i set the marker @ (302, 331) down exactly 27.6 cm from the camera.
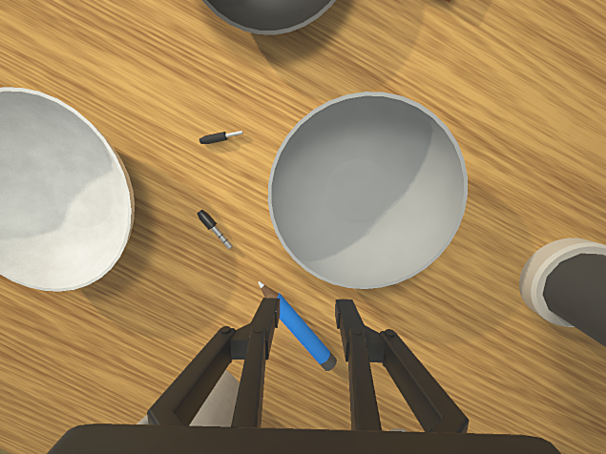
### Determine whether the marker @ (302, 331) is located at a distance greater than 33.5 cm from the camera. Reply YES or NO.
NO

